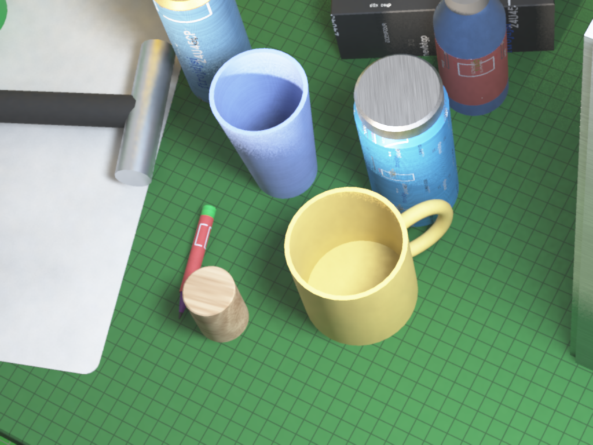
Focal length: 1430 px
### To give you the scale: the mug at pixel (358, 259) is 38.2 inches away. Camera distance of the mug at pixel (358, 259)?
It's 38.2 inches.

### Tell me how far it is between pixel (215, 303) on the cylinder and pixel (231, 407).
I get 2.9 inches.

